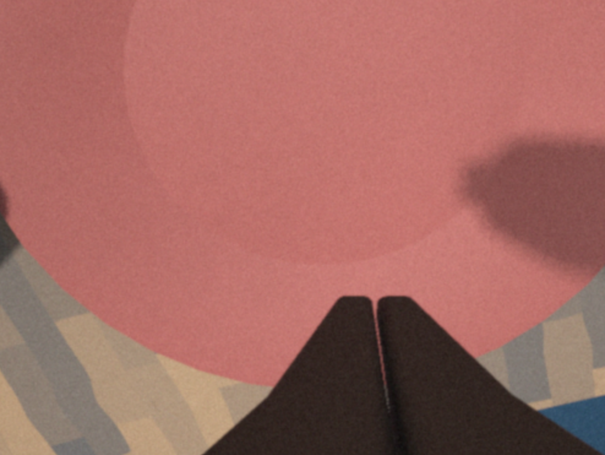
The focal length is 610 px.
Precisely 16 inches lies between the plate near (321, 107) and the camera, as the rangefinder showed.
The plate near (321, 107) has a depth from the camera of 16 inches.
